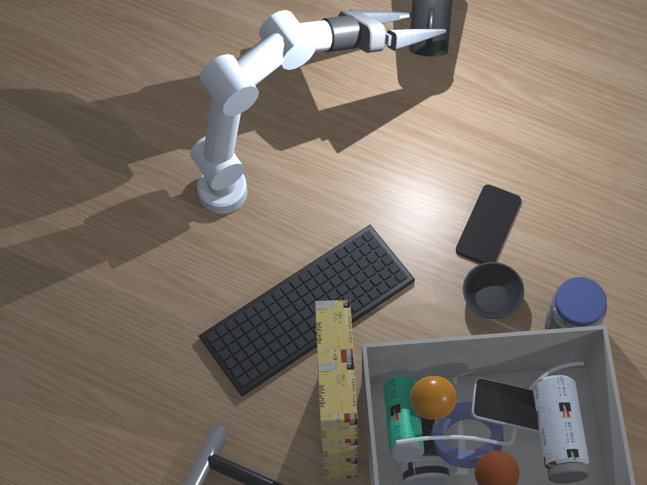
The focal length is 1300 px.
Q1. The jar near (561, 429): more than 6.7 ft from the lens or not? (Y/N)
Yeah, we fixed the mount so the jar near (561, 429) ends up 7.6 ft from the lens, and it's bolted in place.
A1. Y

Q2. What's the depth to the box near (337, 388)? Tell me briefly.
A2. The depth at the box near (337, 388) is 7.3 ft.

